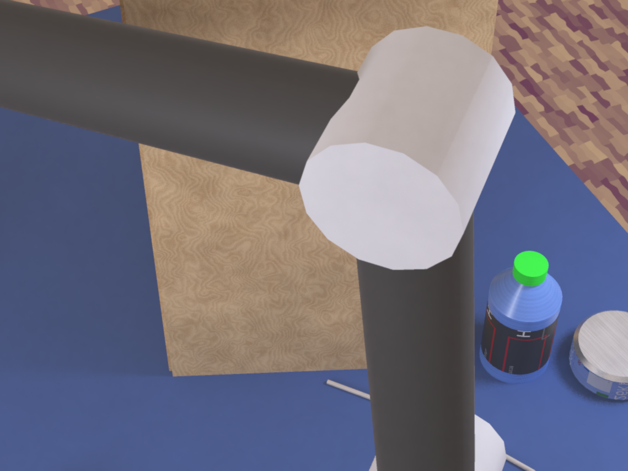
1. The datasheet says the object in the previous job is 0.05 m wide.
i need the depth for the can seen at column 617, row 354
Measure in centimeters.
121.5
